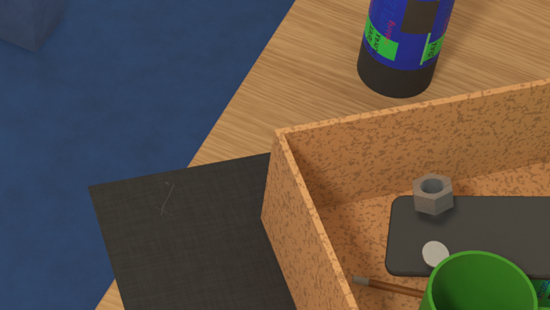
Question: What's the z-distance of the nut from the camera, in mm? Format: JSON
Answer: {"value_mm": 1043}

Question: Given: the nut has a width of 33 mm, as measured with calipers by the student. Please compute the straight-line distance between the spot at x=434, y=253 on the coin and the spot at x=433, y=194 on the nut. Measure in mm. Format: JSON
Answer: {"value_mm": 49}

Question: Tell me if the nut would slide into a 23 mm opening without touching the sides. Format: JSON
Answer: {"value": false}

